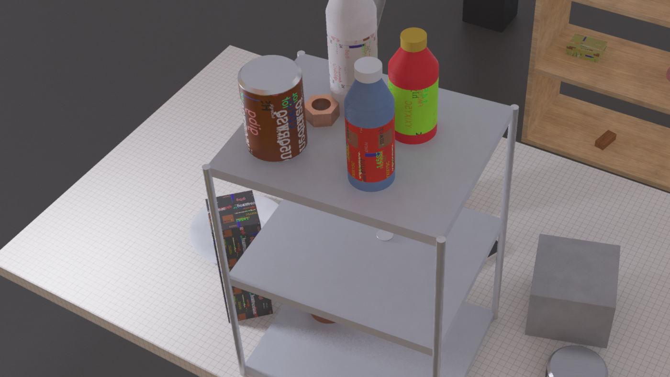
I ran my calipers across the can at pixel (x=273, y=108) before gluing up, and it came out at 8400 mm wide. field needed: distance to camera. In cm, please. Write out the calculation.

8400 mm can't be right, so I'll go by the picture.
Real size: about 7.3 cm
Endpoints: (242, 113), (304, 104)
Size in pixels = sqrt((304 - 242)^2 + (113 - 104)^2) = 63 px
Focal length: about 1020 px
Depth = focal length * real size / size in pixels = 1020 * 7.3 / 63 = 118.2 cm
